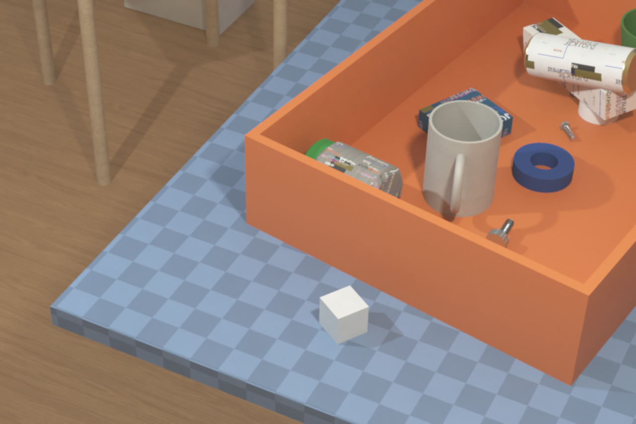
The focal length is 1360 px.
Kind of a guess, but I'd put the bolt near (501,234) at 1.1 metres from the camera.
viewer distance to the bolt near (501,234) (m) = 1.4
